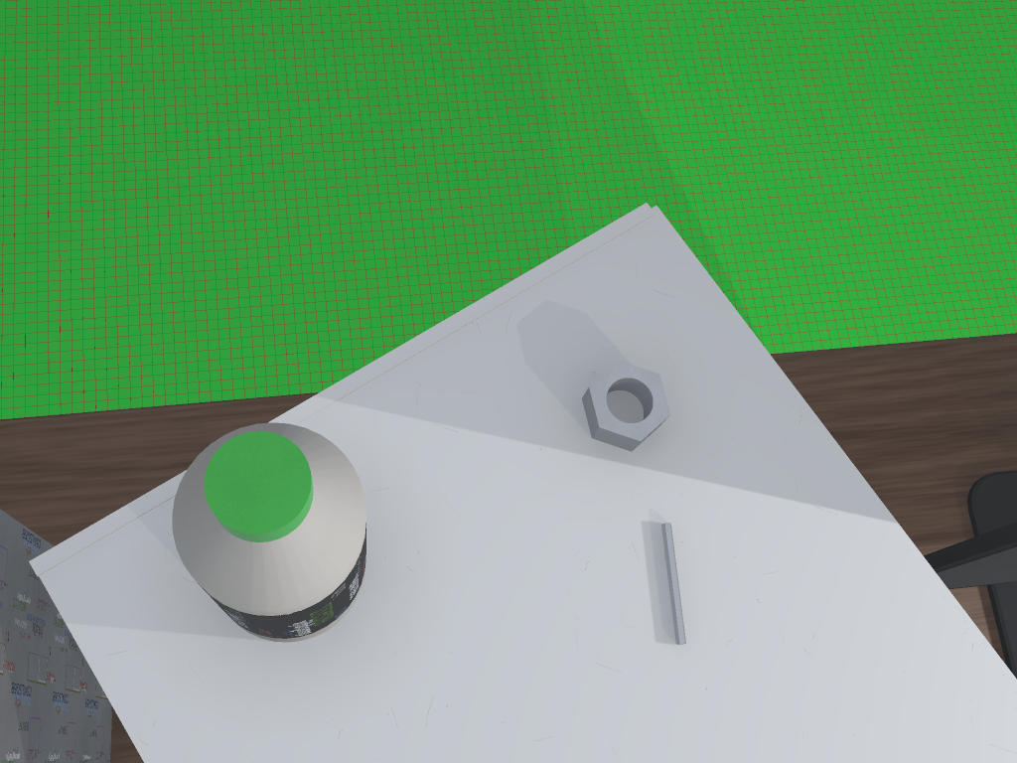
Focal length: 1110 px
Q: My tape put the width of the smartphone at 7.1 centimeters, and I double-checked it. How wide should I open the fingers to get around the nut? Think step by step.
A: Depth ≈ 47.6 cm
Edge pixels: (591, 436), (658, 375)
Apparent size = √((658 − 591)² + (436 − 375)²) = 91 px
Actual size = depth × apparent size ÷ focal length = 47.6 × 91 ÷ 1110 = 3.9 cm
